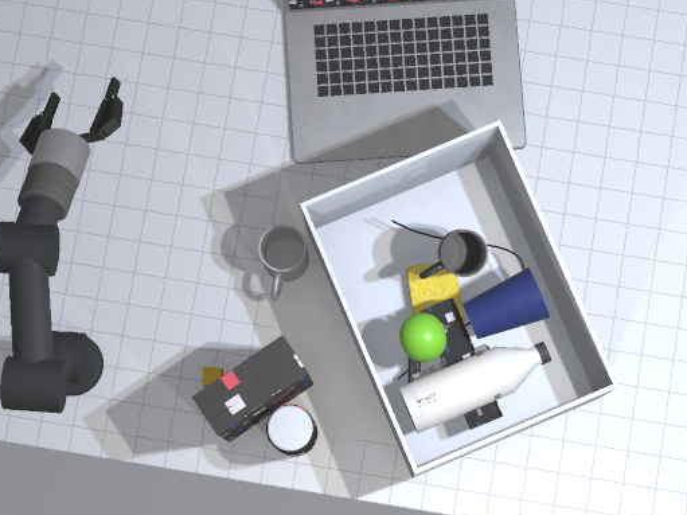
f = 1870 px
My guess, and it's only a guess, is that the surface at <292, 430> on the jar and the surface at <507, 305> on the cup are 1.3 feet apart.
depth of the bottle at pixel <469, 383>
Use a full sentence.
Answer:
Along the camera's viewing axis, the bottle at pixel <469, 383> is 8.4 feet out.
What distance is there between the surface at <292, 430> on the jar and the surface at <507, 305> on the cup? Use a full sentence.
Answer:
As the crow flies, the surface at <292, 430> on the jar to the surface at <507, 305> on the cup is 1.1 feet.
